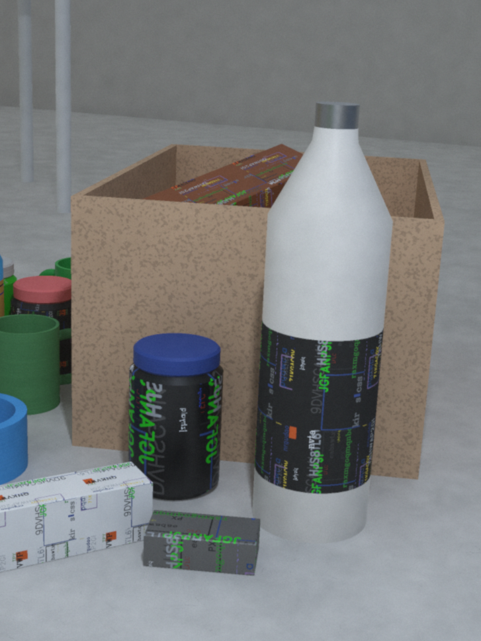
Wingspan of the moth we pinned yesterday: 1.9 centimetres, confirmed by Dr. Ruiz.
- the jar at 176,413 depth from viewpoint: 75.6 centimetres
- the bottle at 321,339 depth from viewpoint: 68.3 centimetres
